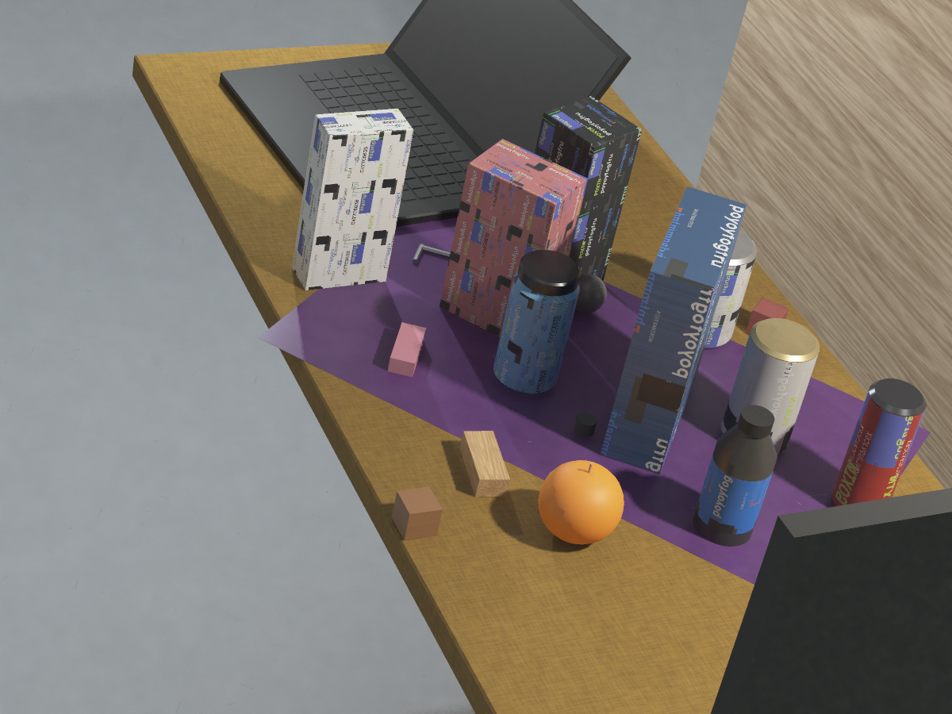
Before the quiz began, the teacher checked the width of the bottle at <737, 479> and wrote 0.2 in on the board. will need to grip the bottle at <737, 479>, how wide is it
I think there's been a mix-up: it looks like 0.2 feet, not 0.2 in.

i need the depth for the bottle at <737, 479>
around 6.3 feet

